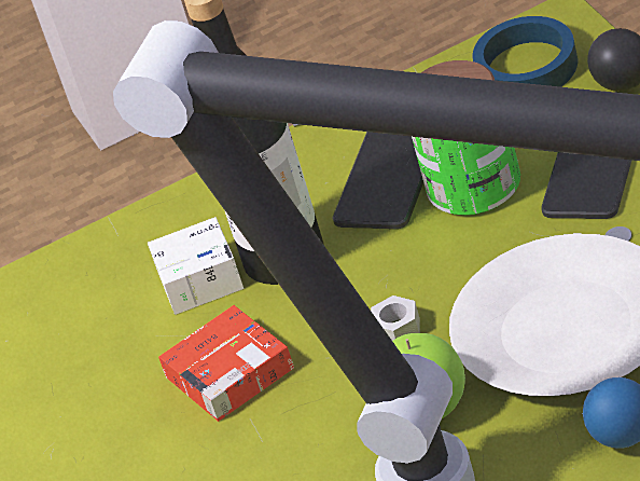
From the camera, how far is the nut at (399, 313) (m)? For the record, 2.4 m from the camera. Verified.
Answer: 2.4 m
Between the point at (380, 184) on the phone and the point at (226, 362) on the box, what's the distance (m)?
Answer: about 0.27 m
